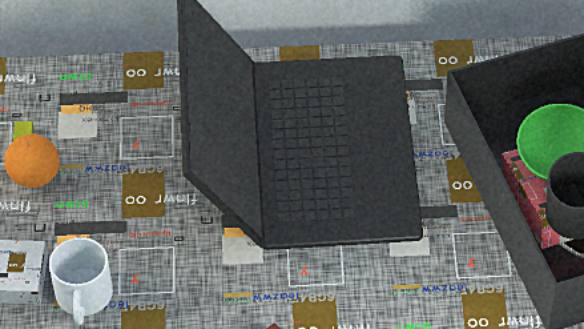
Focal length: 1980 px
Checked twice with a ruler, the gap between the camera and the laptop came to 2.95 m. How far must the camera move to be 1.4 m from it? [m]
1.55 m

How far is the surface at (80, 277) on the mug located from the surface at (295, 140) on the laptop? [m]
0.38 m

